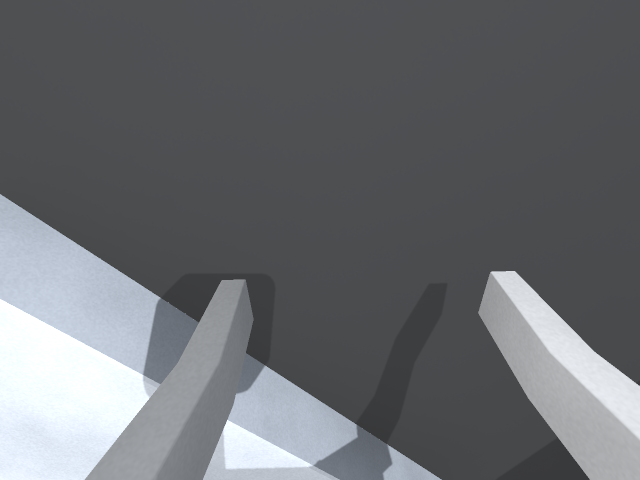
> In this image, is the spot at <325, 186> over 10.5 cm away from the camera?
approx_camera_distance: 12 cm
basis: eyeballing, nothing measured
No
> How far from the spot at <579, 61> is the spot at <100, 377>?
14.1 cm
